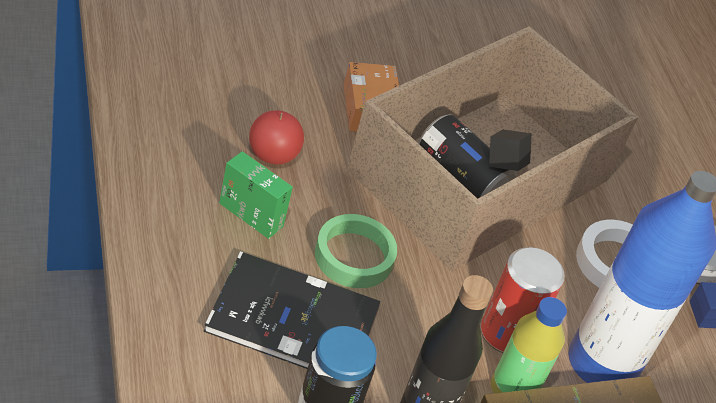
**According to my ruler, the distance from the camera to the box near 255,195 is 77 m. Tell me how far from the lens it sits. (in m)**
That 77 m doesn't fit this picture. I'd estimate 1.54 m.

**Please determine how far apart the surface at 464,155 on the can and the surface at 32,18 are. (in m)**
They're about 1.8 m apart.

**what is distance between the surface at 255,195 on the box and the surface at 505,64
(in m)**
Looks like 0.43 m.

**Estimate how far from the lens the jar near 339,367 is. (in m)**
About 1.33 m.

